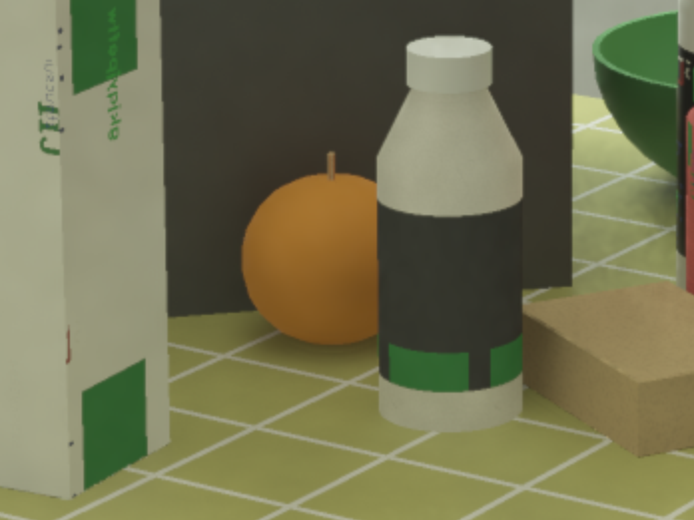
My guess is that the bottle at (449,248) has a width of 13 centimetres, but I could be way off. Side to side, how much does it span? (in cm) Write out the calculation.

Distance from the camera ≈ 147.4 cm
Edge pixels: (377, 234), (521, 234)
Apparent size = 521 − 377 = 144 px
Focal length ≈ 4150 px
Actual size = distance from the camera × apparent size / focal length = 147.4 × 144 / 4150 = 5.1 cm
